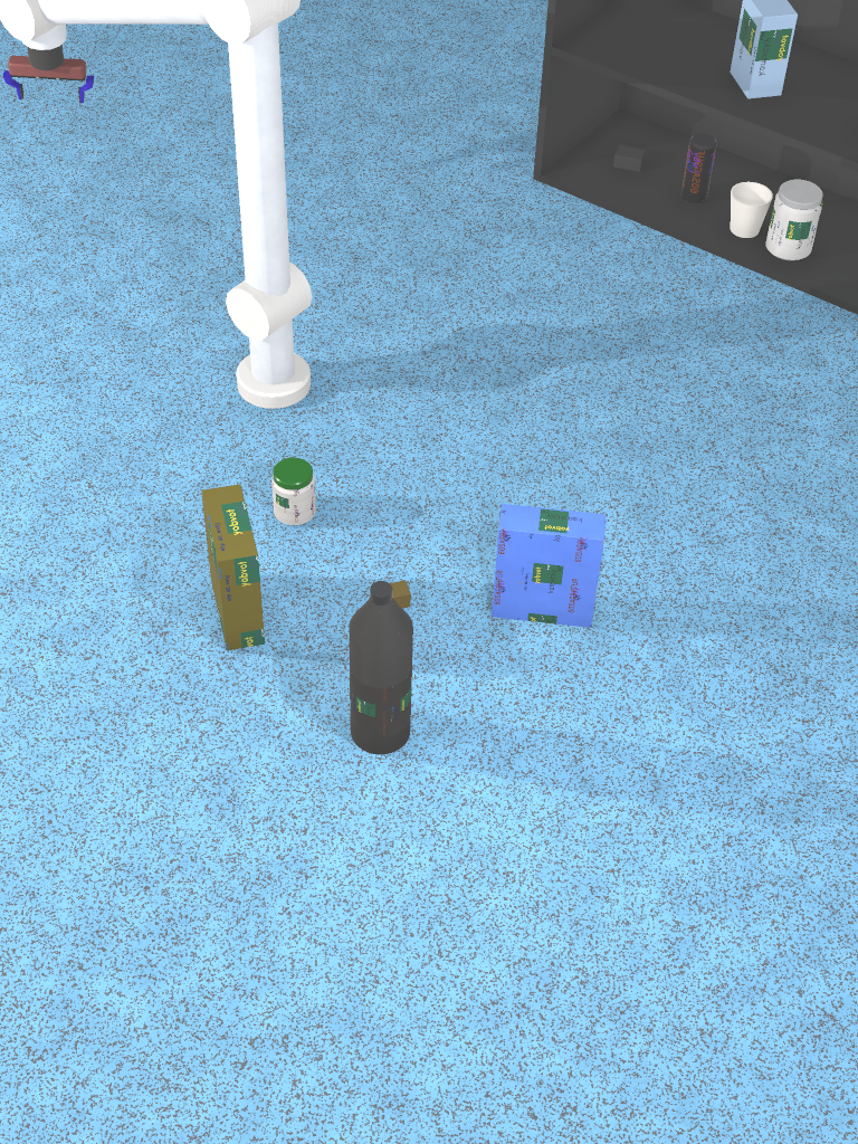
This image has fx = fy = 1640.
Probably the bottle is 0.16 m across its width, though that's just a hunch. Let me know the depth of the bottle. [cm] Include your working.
Actual size ≈ 8.5 cm
Opposite edges: (350, 668), (411, 668)
Apparent size = 411 - 350 = 61 px
Depth = focal length · actual size / apparent size = 1640 · 8.5 / 61 = 228.5 cm
